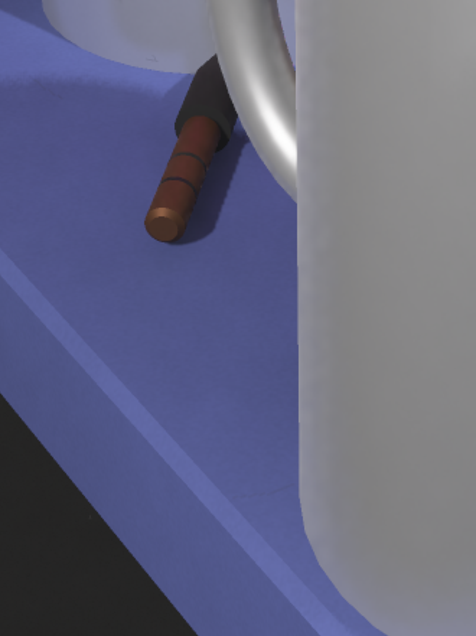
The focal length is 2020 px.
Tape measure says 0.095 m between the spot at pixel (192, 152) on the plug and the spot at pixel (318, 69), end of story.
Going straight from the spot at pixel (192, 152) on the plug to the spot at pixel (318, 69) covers 0.095 m.
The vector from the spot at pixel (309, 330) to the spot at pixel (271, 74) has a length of 0.047 m.
